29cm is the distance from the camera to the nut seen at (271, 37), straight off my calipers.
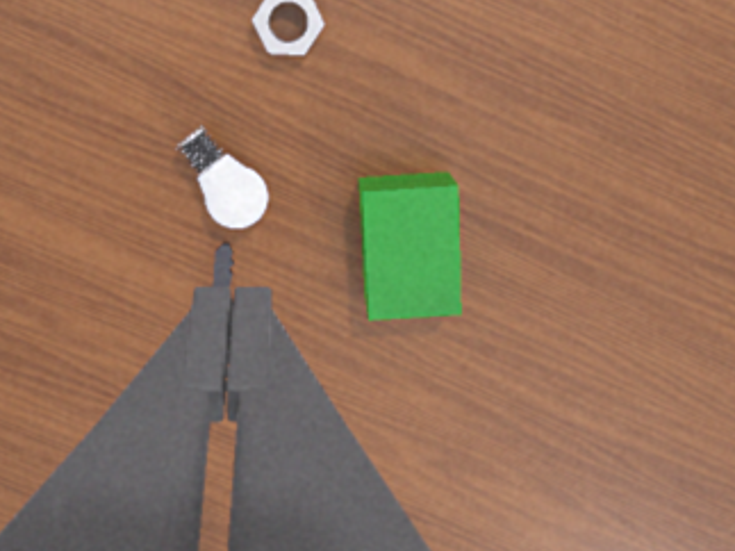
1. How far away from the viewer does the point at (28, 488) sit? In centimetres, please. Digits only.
35.1
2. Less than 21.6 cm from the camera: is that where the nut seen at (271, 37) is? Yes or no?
No
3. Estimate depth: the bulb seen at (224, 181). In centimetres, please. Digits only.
29.7
